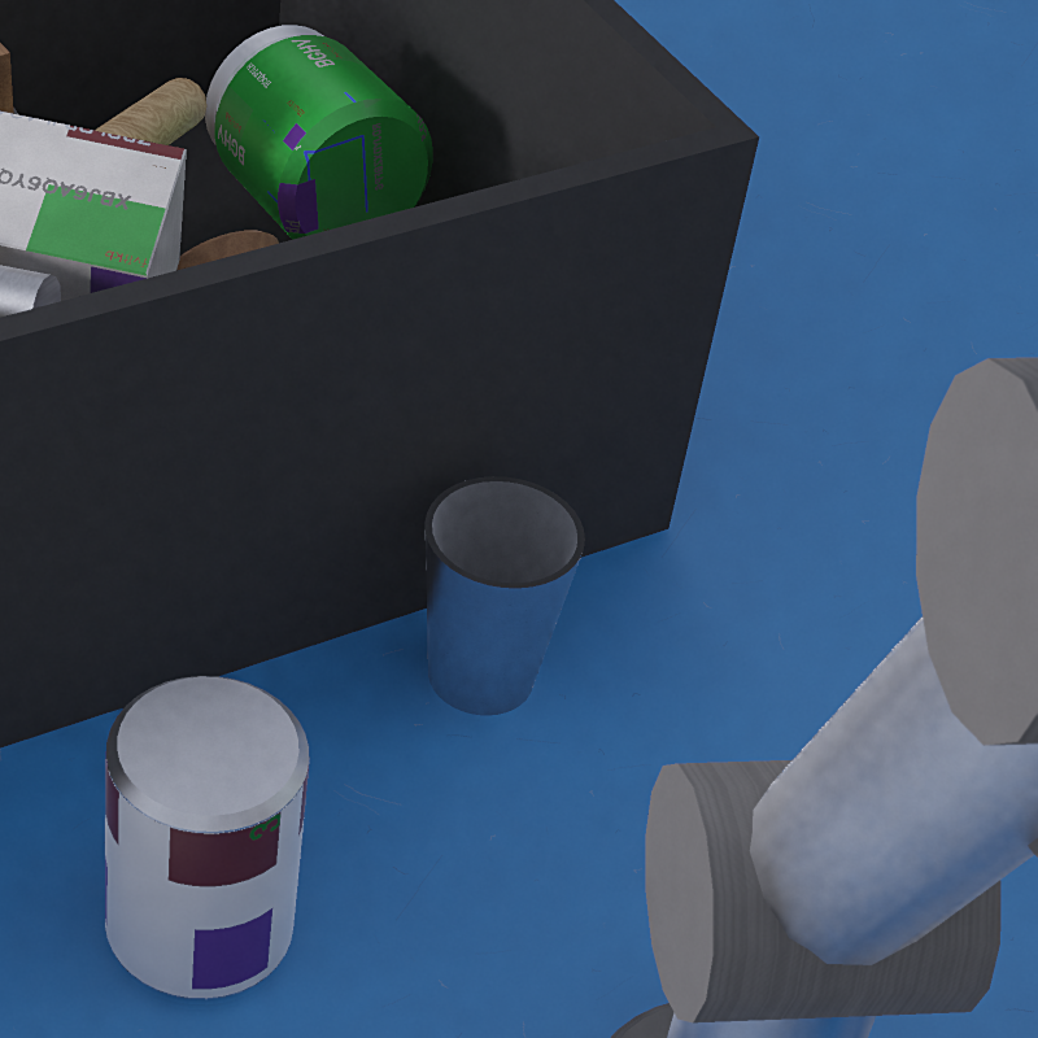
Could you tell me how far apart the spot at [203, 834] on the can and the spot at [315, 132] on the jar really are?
The Euclidean distance from the spot at [203, 834] on the can to the spot at [315, 132] on the jar measures 385 millimeters.
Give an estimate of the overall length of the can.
The longest visible dimension of the can is 126 millimeters.
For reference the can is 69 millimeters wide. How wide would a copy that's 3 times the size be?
It works out to 207 millimeters.
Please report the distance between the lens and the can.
The depth of the can is 821 millimeters.
